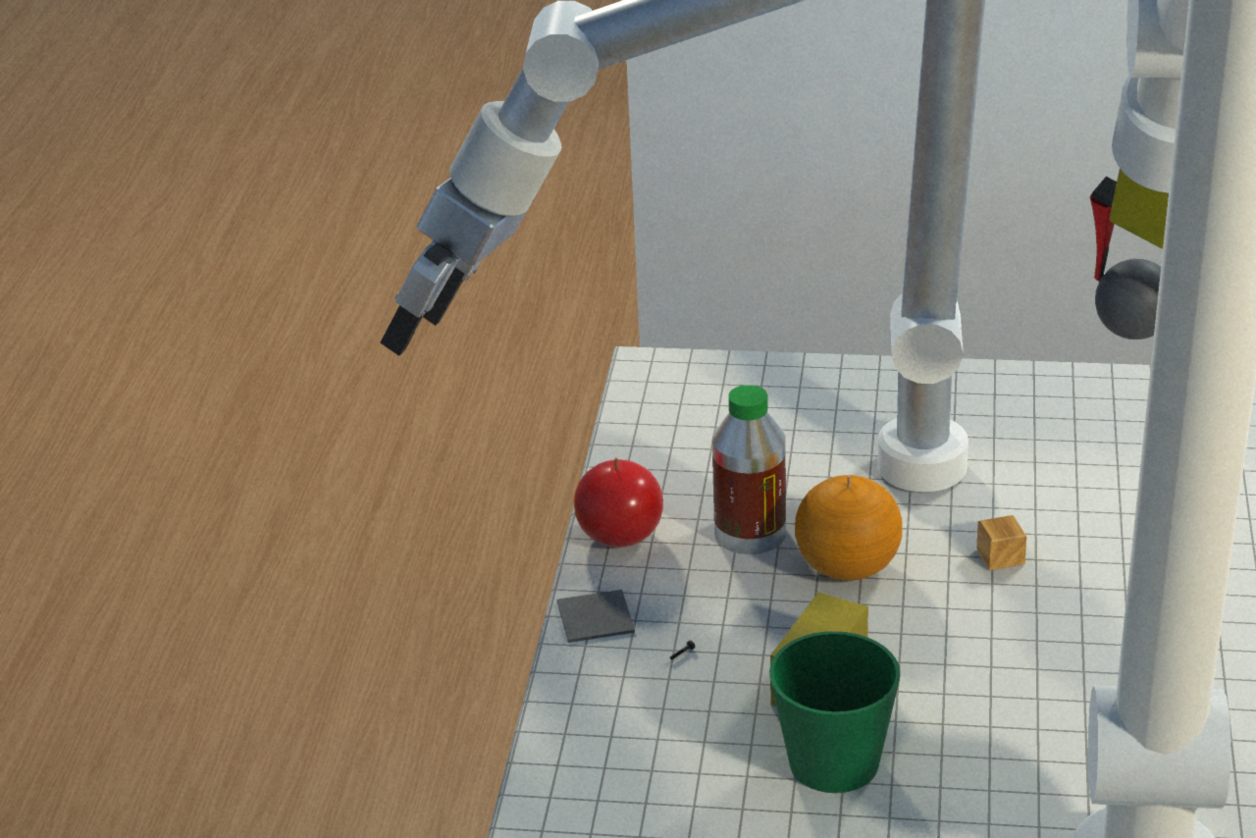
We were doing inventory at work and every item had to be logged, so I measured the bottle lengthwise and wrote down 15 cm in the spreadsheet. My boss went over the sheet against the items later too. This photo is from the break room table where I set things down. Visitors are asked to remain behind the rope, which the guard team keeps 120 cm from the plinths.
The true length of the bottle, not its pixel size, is 15 cm.
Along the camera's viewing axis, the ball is 182 cm out.
